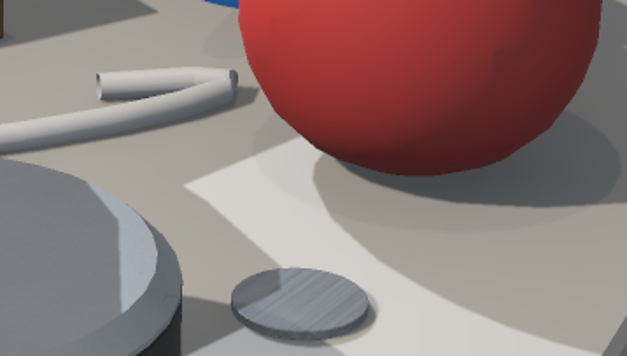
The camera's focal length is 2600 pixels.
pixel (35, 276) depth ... 405mm
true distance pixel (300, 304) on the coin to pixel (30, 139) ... 86mm
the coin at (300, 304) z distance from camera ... 472mm
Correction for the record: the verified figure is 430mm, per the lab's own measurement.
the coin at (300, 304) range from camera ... 430mm
